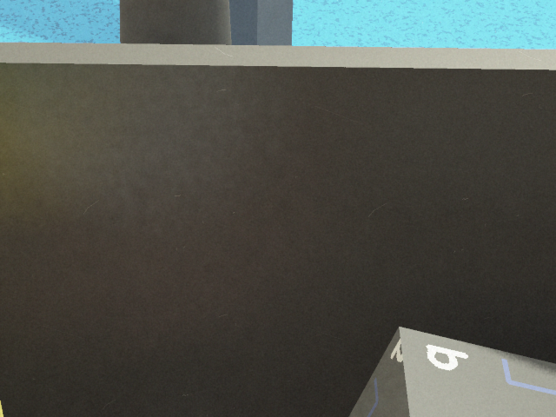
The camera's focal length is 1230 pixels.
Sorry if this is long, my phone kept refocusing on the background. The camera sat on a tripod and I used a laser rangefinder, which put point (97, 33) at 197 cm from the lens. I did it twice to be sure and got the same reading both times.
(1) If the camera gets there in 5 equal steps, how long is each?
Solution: 39.4 cm
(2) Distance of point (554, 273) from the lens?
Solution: approximately 31.2 cm
